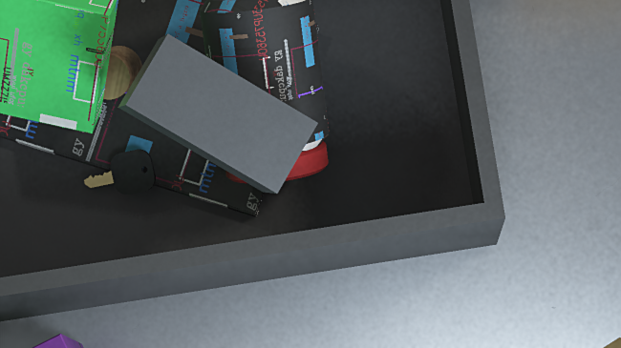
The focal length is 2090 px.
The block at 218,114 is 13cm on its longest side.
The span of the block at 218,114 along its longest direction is 13cm.
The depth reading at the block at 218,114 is 151.1cm.
